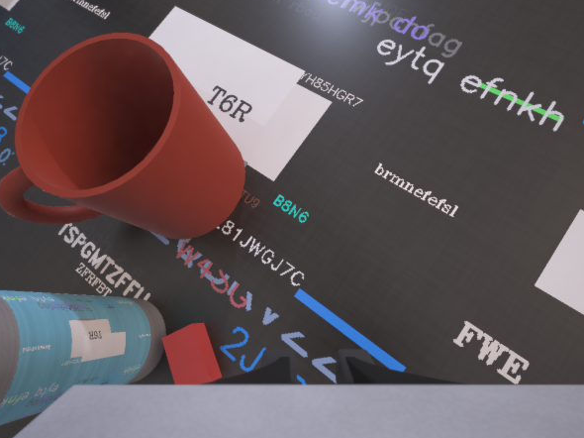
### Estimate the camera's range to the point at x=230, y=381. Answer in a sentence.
It's roughly 73 mm from the lens.

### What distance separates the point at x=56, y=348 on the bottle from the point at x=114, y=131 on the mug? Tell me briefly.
Close to 121 mm.

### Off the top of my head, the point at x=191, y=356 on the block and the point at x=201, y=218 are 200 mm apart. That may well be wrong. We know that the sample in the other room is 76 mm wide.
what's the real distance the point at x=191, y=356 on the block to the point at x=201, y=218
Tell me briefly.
Estimated: 70 mm.

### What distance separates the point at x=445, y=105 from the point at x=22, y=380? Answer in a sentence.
It's about 229 mm.

